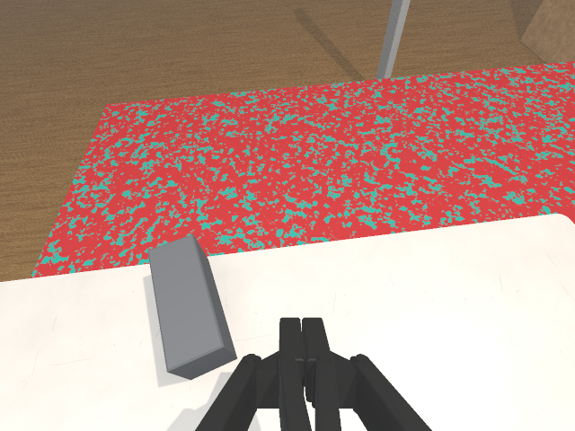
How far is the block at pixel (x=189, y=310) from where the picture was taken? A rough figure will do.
0.23 m.
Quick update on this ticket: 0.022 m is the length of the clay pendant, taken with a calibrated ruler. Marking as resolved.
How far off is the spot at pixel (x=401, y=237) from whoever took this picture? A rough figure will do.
0.32 m.
